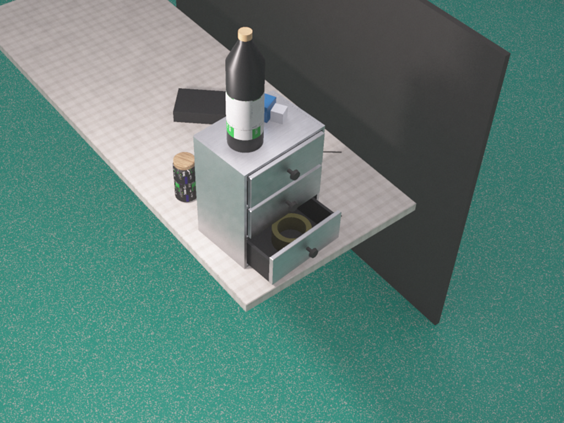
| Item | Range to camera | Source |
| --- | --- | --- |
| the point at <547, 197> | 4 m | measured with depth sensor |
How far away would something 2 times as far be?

8 m

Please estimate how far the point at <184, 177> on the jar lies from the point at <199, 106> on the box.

0.42 m

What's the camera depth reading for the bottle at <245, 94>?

2.2 m

